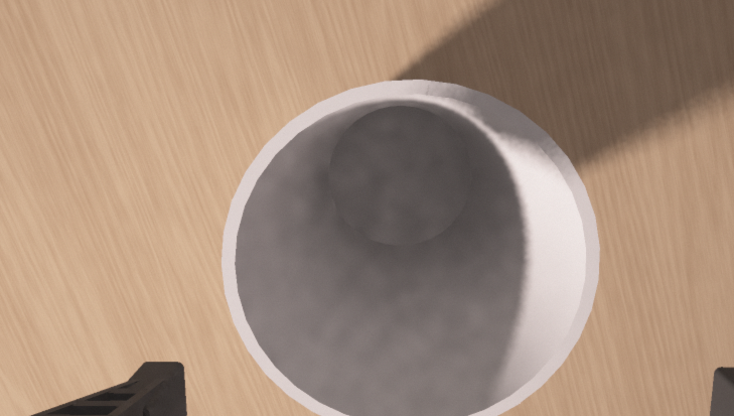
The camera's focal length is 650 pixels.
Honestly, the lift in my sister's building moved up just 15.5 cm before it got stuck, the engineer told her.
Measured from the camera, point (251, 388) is 26.8 cm away.
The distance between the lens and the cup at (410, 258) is 23.6 cm.
